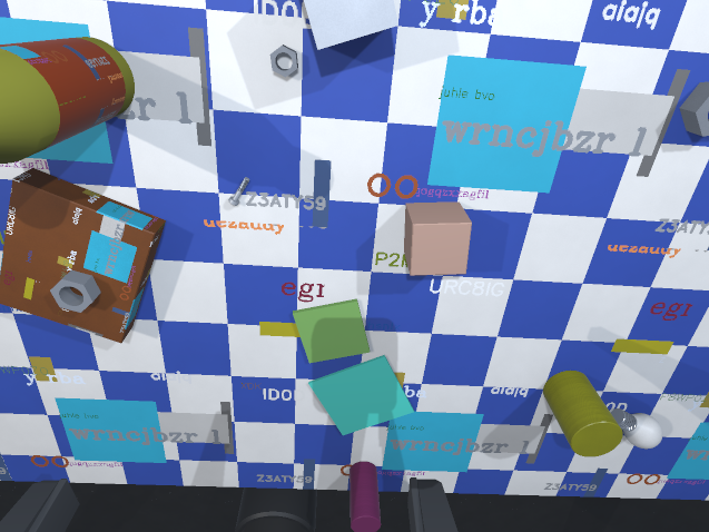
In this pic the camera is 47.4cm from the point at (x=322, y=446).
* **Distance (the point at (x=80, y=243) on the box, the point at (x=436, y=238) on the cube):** 25.3cm
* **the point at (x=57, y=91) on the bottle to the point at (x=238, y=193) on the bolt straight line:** 13.1cm
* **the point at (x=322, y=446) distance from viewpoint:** 47.4cm
